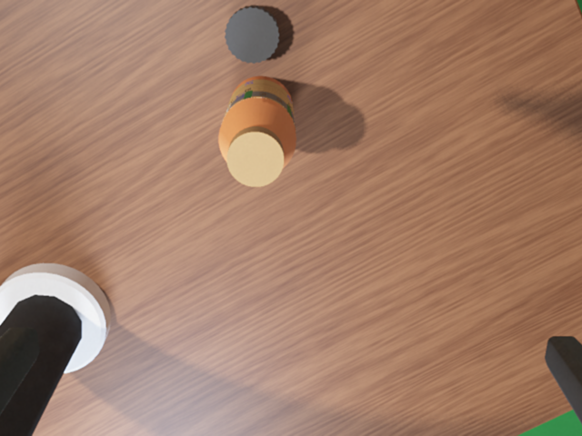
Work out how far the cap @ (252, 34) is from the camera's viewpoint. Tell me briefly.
Looks like 16.7 inches.

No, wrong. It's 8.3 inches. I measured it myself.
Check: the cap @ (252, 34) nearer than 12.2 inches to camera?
Yes

